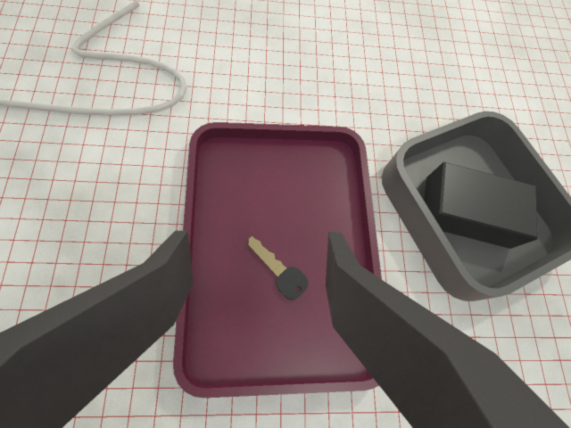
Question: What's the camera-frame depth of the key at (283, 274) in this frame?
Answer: 0.235 m.

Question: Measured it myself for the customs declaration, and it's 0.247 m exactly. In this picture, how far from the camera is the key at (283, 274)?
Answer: 0.247 m.

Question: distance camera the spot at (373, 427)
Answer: 0.226 m.

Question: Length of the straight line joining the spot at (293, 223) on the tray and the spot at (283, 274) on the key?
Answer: 0.04 m.

